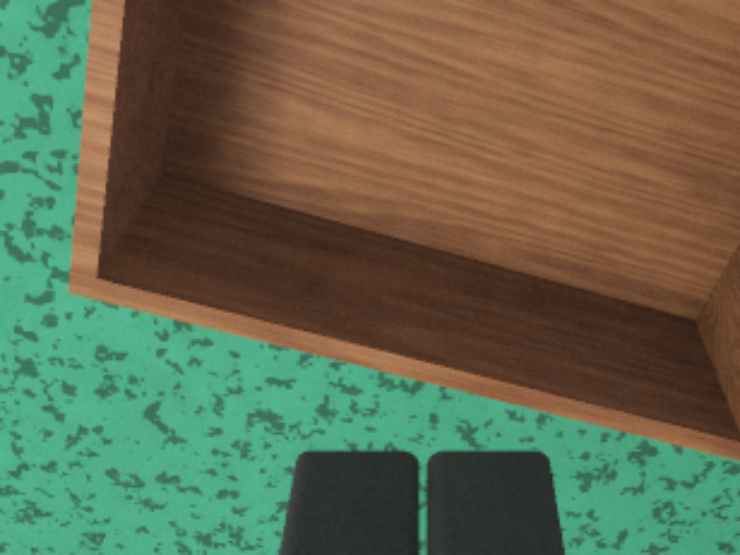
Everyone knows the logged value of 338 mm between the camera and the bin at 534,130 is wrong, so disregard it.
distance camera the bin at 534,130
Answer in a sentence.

The bin at 534,130 sits 258 mm from the camera.

